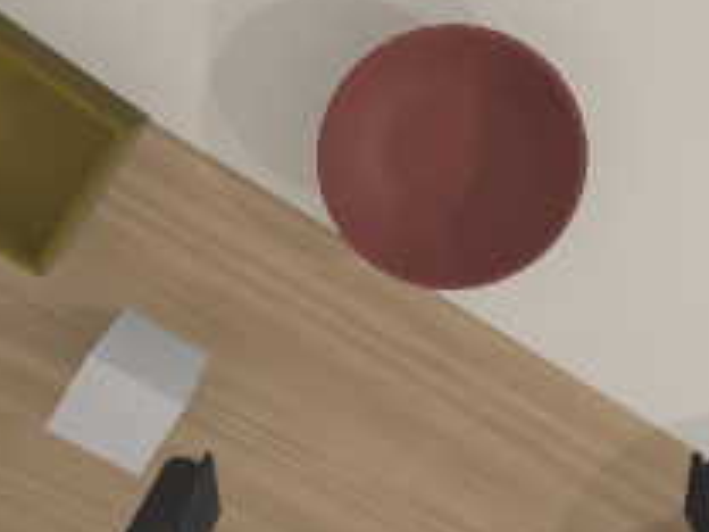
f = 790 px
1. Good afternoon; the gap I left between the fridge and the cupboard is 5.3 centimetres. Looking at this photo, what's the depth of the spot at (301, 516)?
Depth: 41.9 centimetres.
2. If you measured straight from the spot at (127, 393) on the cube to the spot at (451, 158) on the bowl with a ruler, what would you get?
Just about 17 centimetres.
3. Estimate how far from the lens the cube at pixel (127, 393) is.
It's about 34.5 centimetres away.
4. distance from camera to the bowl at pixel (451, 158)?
The bowl at pixel (451, 158) sits about 33.5 centimetres away.
